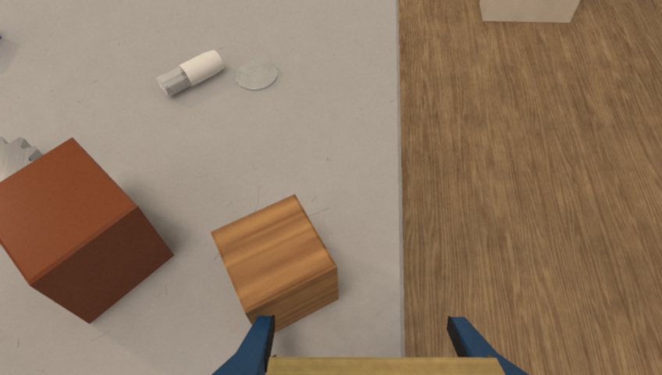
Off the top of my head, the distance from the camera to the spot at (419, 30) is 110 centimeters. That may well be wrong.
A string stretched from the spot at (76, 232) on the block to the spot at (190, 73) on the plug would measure 13 centimeters.
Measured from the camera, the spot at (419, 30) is 126.1 centimeters away.
